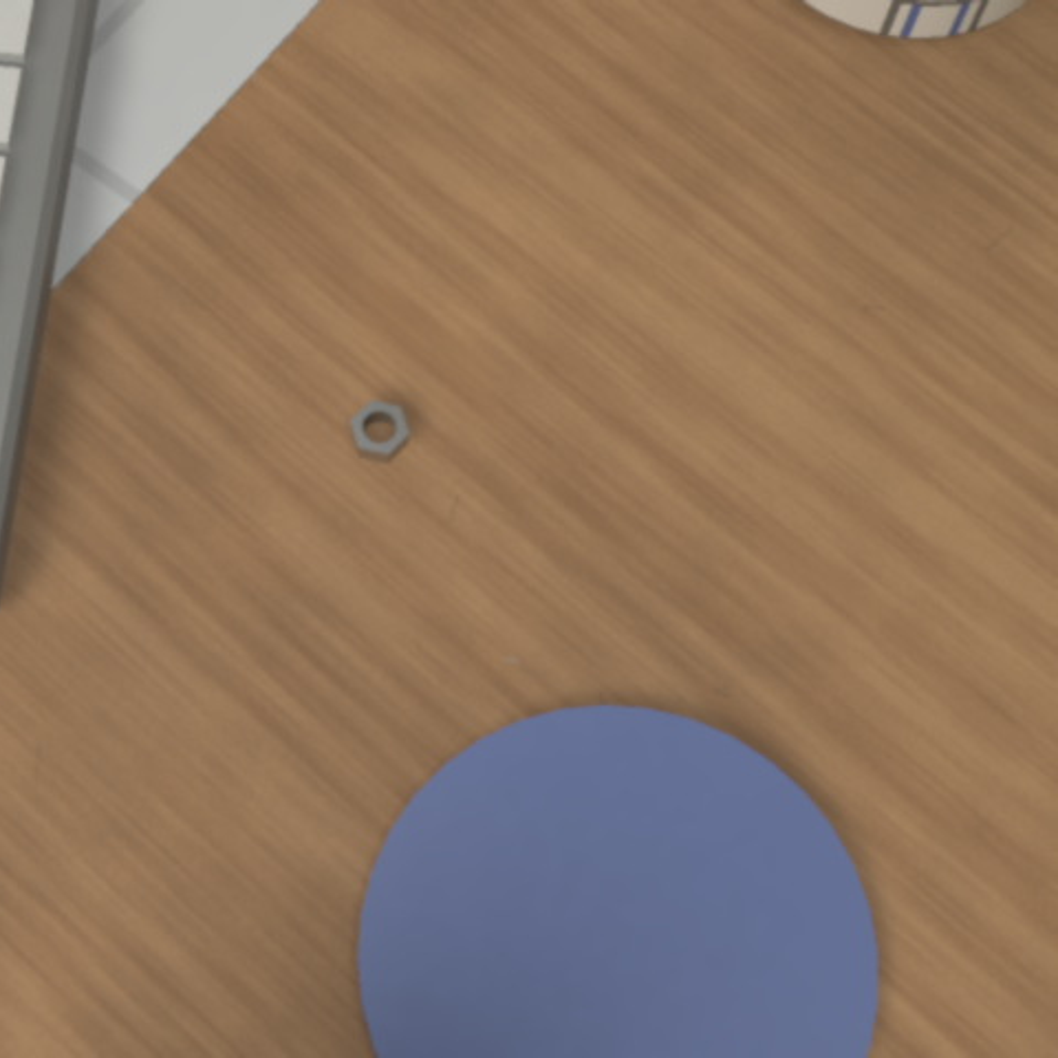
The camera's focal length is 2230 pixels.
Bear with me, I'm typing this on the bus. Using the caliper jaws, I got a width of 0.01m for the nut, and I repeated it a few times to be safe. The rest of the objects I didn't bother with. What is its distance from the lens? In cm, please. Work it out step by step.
Real size = 1.0 cm (given)
Edges: (351, 432), (408, 432)
Size in pixels = 408 - 351 = 57 px
Depth = focal length * real size / size in pixels = 2230 * 1.0 / 57 = 39.1 cm
